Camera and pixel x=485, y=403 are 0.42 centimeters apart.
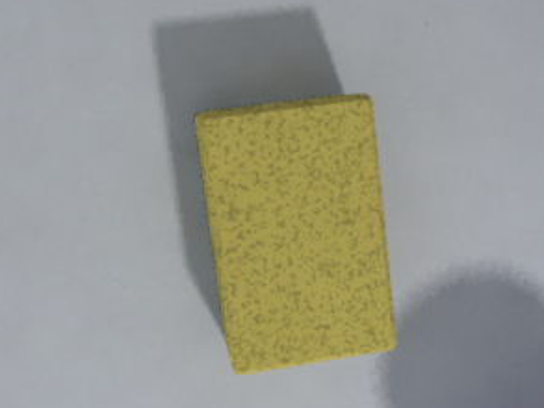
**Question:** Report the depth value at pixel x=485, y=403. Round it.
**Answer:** I think there's been a mix-up: it looks like 33 centimeters, not 0.42 centimeters.

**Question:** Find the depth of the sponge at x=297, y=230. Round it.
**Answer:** about 27 centimeters

